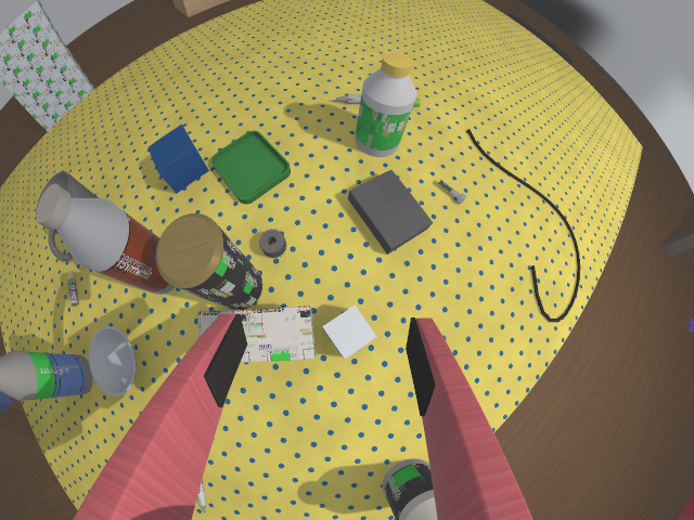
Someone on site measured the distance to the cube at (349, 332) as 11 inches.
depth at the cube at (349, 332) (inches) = 11
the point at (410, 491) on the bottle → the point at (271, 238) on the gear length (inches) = 12
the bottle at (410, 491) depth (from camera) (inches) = 8
